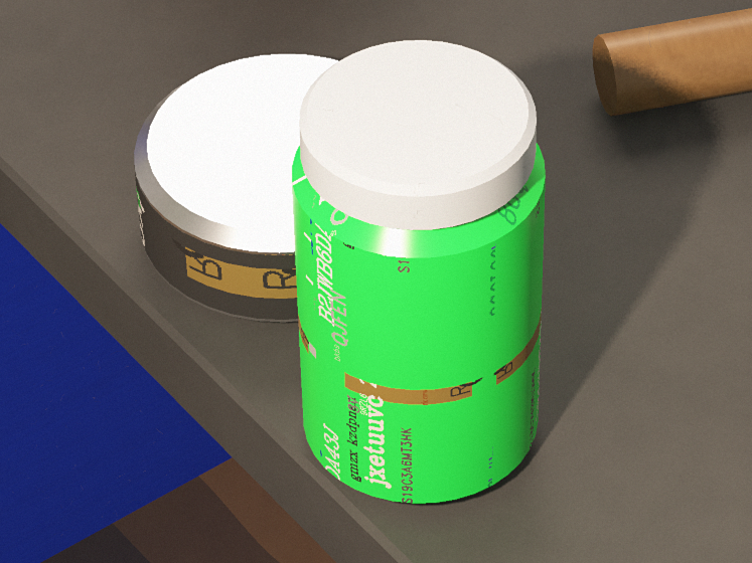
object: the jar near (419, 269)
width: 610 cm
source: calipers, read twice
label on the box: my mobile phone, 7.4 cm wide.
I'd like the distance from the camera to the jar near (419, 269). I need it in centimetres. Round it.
approximately 74 cm

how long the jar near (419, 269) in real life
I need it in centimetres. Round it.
approximately 12 cm

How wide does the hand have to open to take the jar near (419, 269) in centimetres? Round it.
It looks closer to 6 cm, so I'd double-check that 610 cm.

